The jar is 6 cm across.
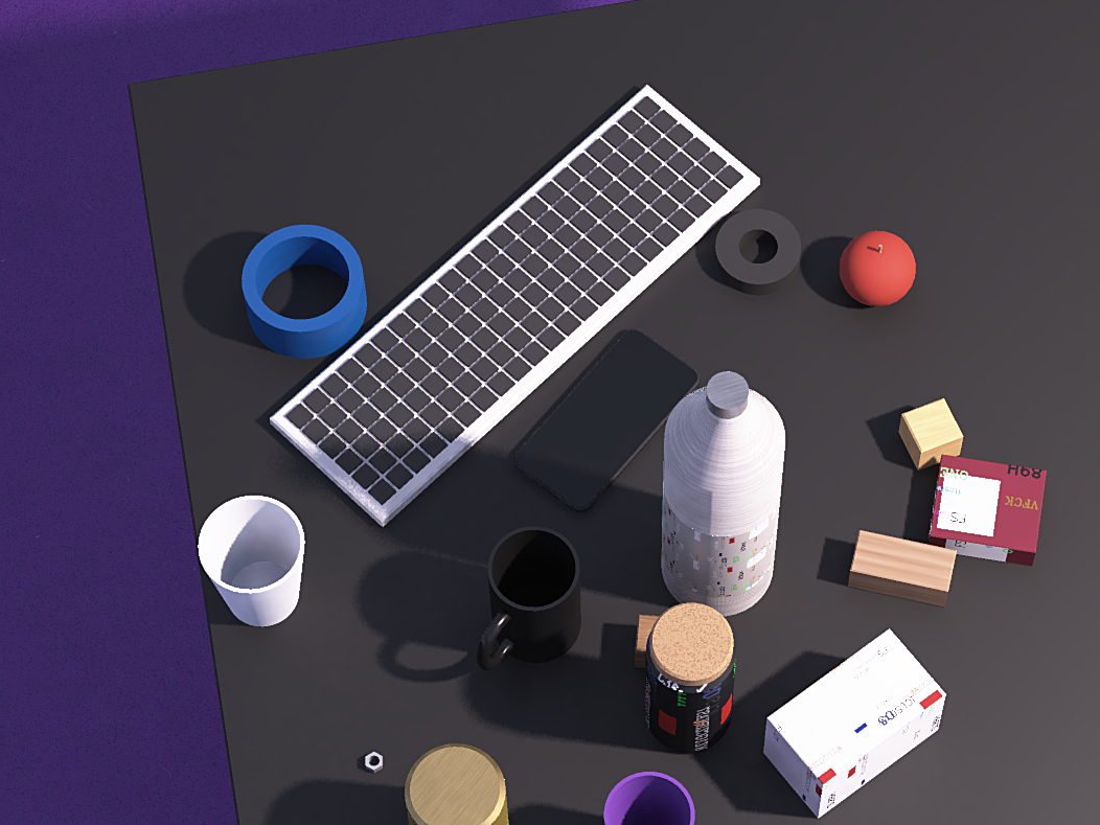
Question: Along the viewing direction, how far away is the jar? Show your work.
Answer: True span ≈ 6.0 cm (as stated)
Edges: (645, 675), (733, 679)
Span in the image = √((733 - 645)² + (679 - 675)²) = 88 px
Focal length ≈ 3530 px
Depth = focal length × true span / span in the image = 3530 × 6.0 / 88 = 240.7 cm
